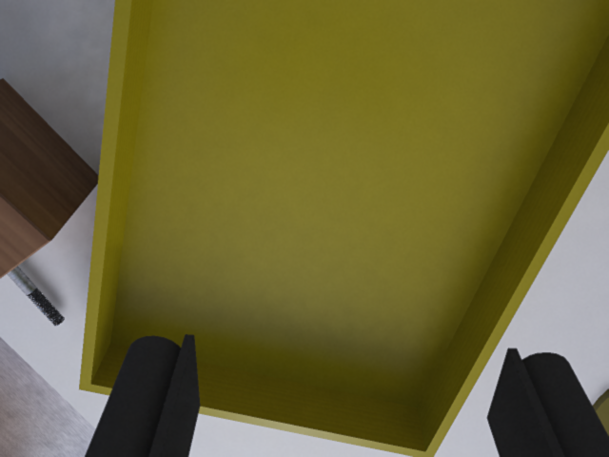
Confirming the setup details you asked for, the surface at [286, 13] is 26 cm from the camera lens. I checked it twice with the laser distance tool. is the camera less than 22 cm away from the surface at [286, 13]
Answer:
no
